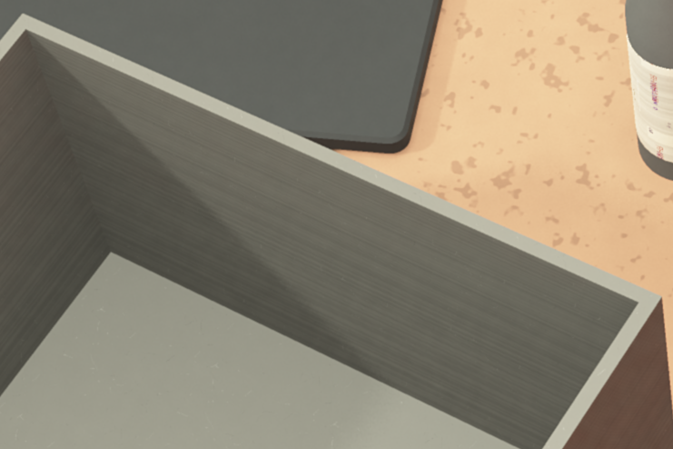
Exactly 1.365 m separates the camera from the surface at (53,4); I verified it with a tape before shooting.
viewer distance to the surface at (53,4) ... 1.365 m
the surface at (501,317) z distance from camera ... 1.11 m
